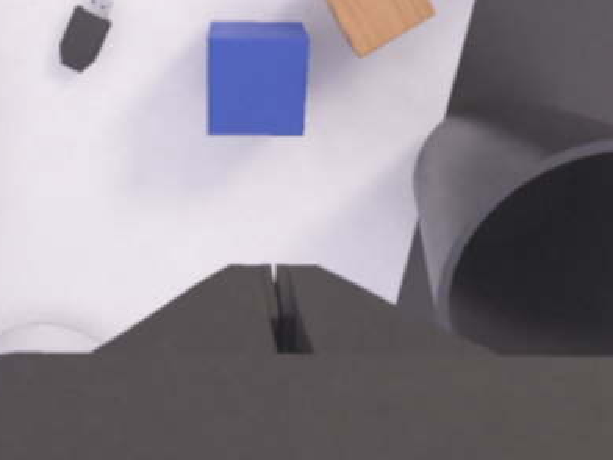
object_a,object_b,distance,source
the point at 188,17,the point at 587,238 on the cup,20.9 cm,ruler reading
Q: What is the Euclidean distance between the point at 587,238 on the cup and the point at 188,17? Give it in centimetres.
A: 20.9 cm.
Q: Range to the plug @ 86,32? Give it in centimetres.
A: 32.3 cm.
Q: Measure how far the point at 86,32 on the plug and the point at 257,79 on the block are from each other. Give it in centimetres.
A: 8.4 cm.
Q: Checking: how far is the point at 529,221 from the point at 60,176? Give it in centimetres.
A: 23.5 cm.
